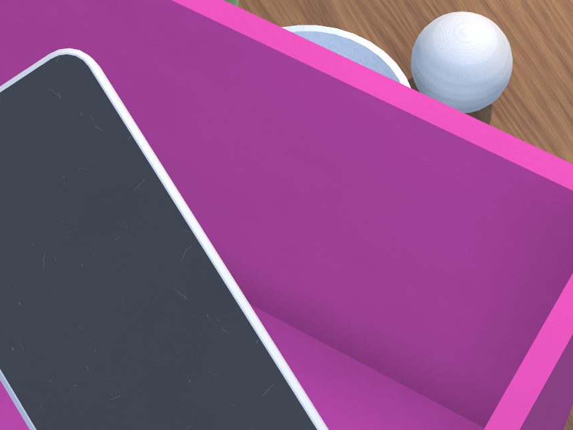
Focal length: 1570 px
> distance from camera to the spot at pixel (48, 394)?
42.3 centimeters.
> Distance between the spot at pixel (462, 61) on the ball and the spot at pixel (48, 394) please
24.3 centimeters.
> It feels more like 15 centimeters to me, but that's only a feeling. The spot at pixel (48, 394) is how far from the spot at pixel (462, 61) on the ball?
24.3 centimeters.
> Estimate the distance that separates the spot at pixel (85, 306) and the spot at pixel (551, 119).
26.6 centimeters.
